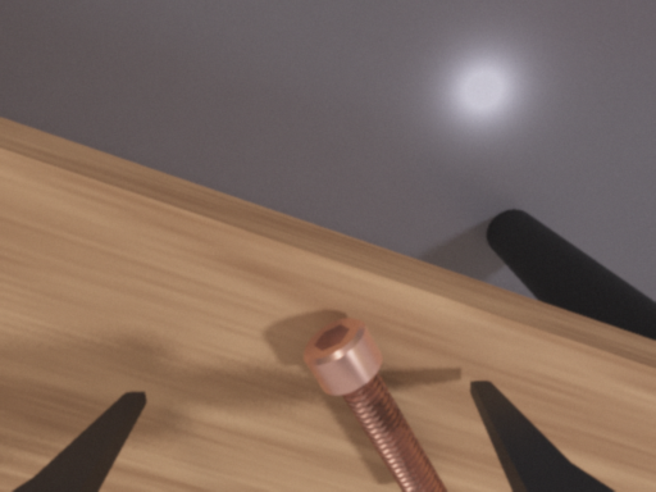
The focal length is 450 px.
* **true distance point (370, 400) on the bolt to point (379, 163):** 70.4 cm
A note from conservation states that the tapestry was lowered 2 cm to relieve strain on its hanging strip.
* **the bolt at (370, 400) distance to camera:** 12 cm
